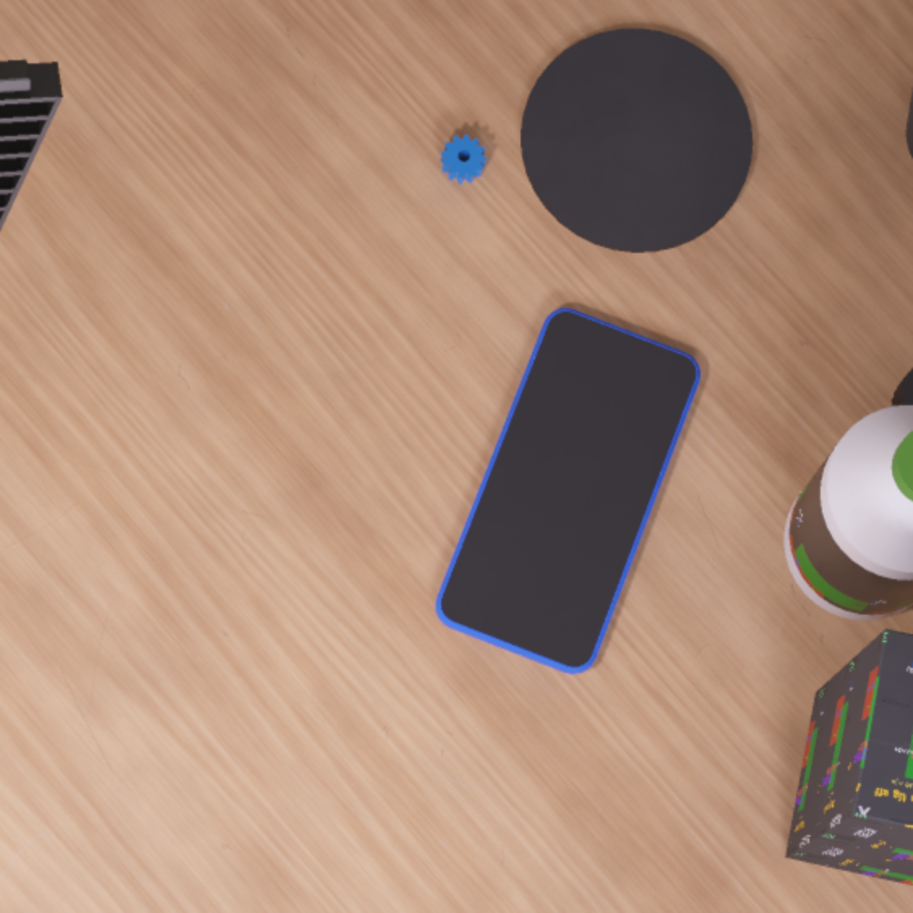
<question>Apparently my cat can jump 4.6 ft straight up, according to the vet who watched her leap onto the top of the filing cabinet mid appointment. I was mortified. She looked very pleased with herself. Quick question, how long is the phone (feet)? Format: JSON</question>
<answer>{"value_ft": 0.5}</answer>
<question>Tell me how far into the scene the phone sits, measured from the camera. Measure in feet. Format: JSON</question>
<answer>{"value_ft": 4.7}</answer>
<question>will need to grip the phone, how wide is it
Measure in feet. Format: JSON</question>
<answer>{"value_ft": 0.2}</answer>
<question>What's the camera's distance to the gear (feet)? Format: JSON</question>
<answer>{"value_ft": 4.8}</answer>
